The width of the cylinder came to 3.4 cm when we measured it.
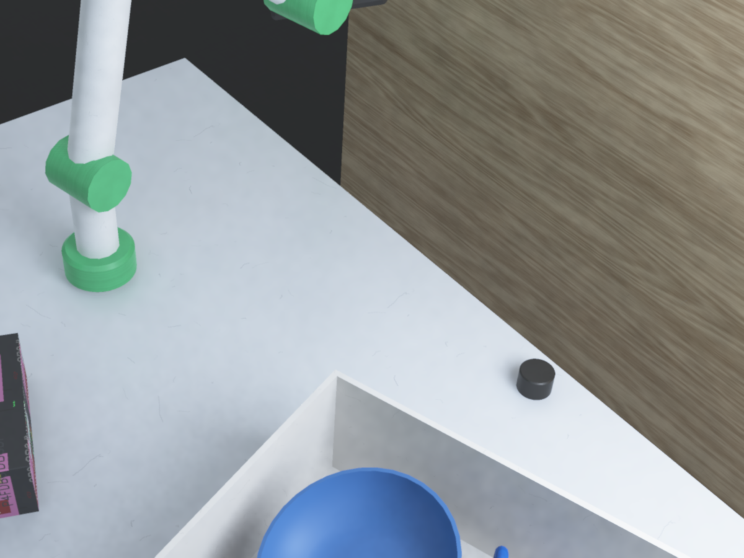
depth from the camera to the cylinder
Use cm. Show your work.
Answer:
True size: about 3.4 cm, as given
Opposite edges: (517, 375), (553, 383)
Size in the image = sqrt((553 - 517)^2 + (383 - 375)^2) = 37 px
Focal length: about 1210 px
Distance = focal length * true size / size in the image = 1210 * 3.4 / 37 = 111.2 cm
